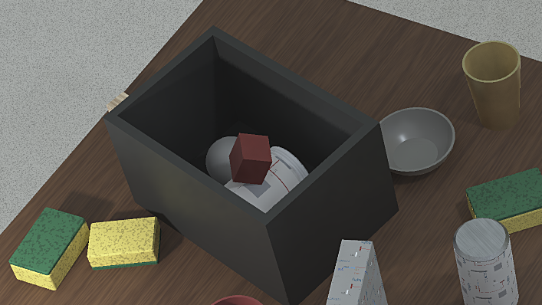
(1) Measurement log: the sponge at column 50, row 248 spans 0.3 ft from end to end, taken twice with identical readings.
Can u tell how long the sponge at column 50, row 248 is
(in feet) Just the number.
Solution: 0.3
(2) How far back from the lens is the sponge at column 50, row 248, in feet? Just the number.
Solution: 6.8
